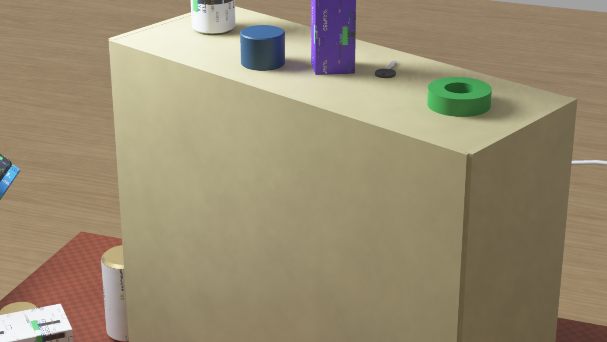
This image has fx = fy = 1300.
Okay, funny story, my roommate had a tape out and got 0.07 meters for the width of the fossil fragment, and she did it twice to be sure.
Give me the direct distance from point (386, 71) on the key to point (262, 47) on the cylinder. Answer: Somewhere around 0.14 meters.
